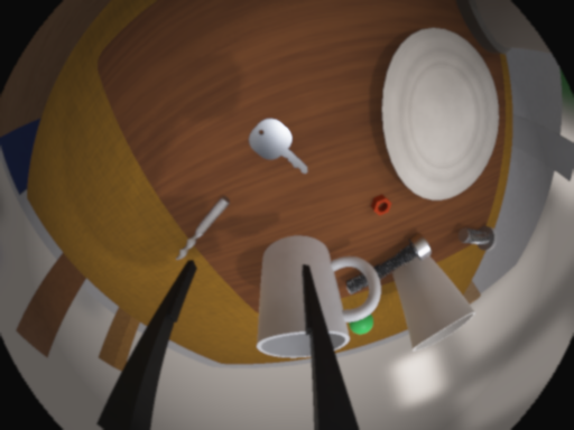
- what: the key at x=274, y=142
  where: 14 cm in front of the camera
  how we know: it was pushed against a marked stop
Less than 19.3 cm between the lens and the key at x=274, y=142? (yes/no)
Yes

